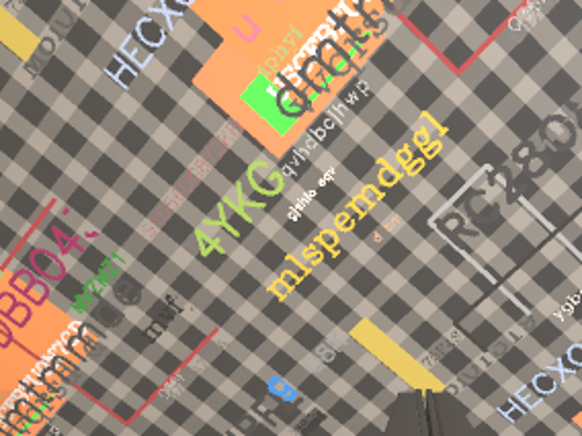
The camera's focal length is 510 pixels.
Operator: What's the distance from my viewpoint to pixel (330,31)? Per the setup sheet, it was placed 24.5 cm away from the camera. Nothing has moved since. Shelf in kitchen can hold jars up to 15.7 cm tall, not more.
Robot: 24.5 cm
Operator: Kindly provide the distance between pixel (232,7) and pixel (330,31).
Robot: 4.9 cm
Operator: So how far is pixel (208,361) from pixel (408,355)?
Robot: 11.9 cm
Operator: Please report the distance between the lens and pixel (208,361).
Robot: 31.1 cm
